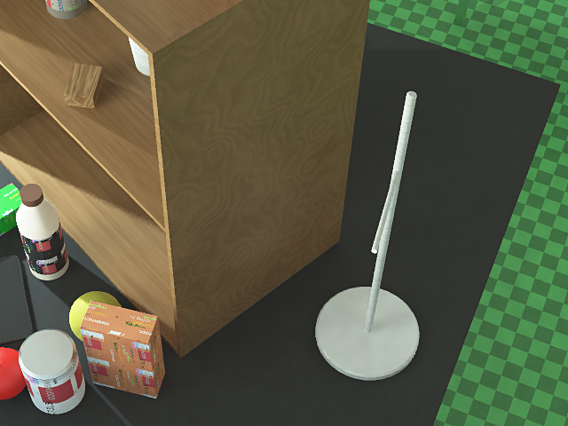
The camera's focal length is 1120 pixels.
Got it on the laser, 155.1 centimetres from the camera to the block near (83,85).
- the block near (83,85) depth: 155.1 centimetres.
